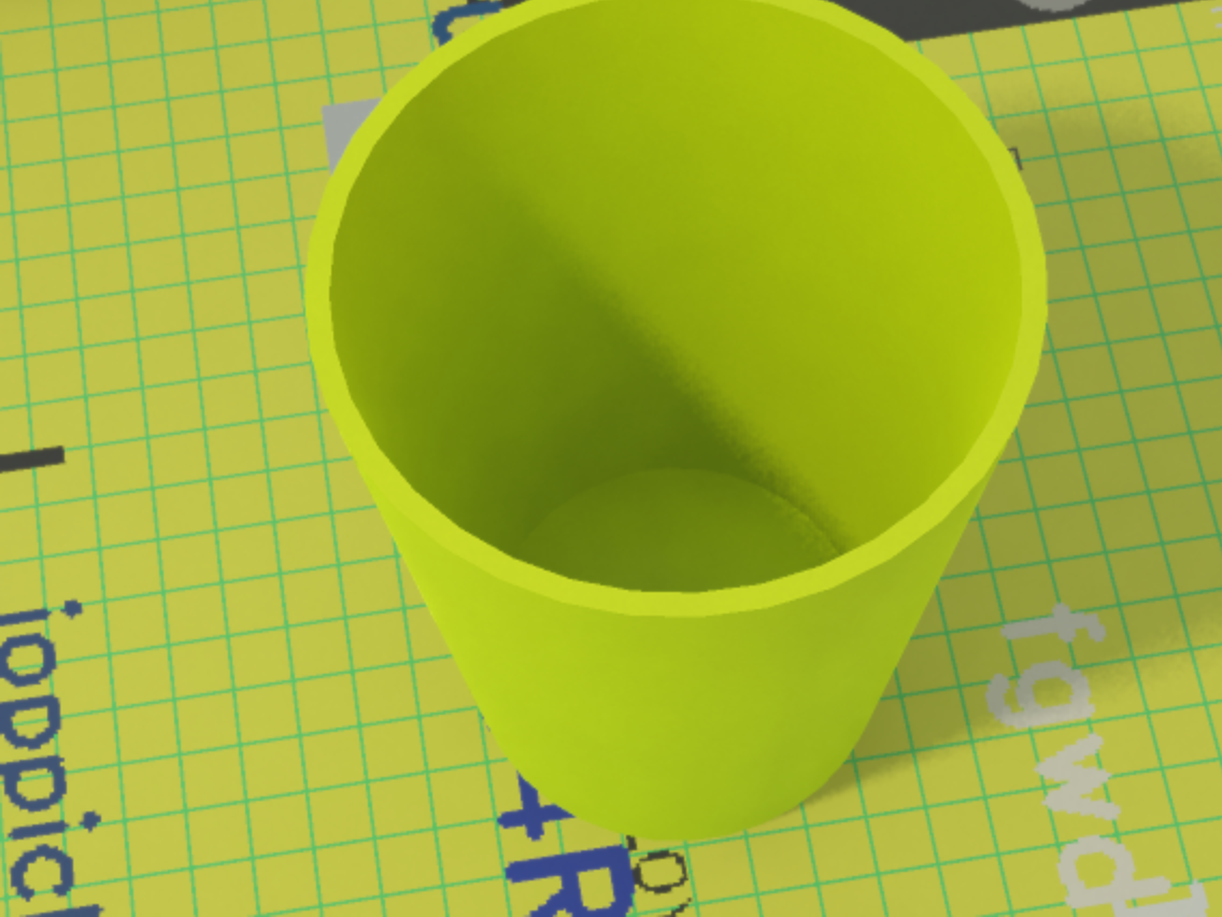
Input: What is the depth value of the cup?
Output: 45.6cm.
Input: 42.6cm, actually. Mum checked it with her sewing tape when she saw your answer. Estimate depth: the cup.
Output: 42.6cm.
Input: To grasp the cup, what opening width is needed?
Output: 8.1cm.
